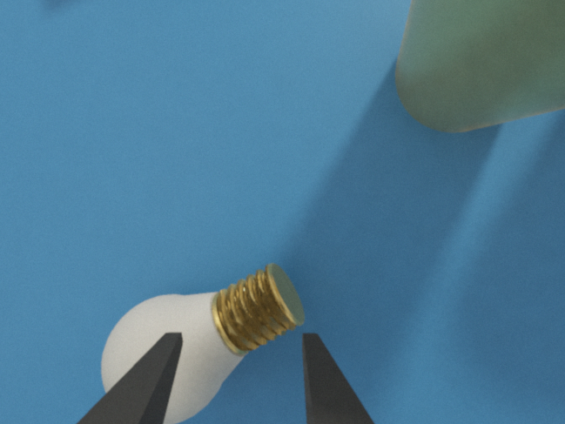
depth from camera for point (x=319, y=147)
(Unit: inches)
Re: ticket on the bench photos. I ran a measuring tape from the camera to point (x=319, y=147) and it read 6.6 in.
That's 6.6 in.
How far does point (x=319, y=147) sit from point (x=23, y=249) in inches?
It comes to 7.1 in.
